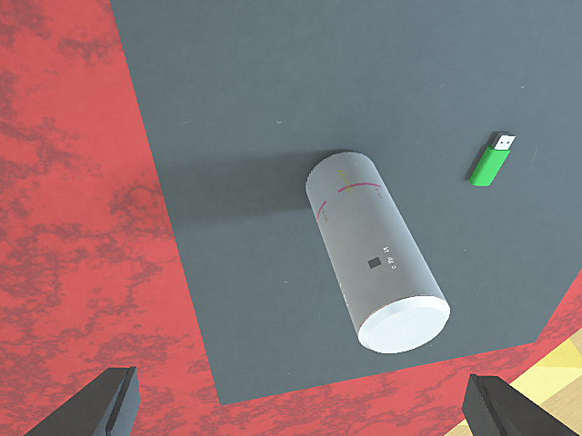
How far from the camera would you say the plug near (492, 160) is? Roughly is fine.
38 centimeters

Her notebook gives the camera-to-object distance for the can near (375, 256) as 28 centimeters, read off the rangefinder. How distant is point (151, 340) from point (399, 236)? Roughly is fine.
28 centimeters

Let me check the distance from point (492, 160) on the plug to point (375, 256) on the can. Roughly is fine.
16 centimeters

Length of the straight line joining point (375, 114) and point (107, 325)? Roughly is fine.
29 centimeters

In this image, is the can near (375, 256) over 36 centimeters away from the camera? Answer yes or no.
No

